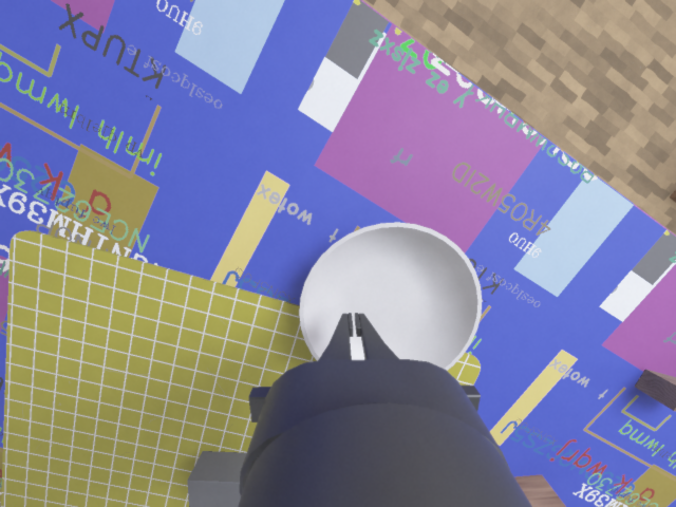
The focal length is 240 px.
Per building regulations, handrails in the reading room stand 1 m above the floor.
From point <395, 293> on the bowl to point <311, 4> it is 0.21 m.
